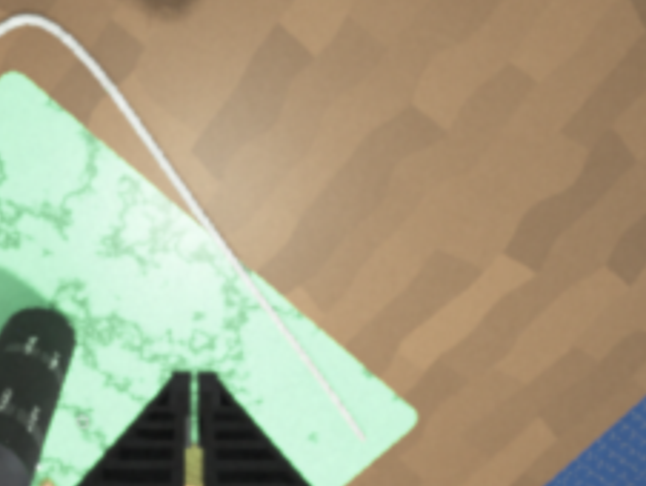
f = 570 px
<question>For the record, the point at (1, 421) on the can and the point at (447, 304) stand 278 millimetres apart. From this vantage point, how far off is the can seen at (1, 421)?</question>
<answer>Depth: 251 millimetres.</answer>
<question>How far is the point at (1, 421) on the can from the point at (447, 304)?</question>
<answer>It comes to 278 millimetres.</answer>
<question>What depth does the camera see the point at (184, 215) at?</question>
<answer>345 millimetres from the camera.</answer>
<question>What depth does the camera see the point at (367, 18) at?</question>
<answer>The depth is 327 millimetres.</answer>
